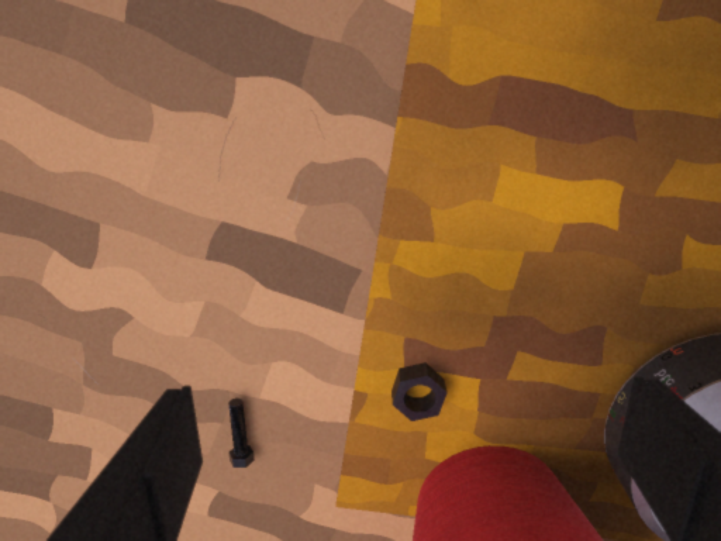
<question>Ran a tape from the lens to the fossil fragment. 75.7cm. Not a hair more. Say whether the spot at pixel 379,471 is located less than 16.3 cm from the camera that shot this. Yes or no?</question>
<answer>No.</answer>
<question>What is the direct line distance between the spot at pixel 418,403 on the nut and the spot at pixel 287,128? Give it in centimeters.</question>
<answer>11.9 cm.</answer>
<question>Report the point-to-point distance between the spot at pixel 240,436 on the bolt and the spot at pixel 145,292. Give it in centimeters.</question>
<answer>7.1 cm.</answer>
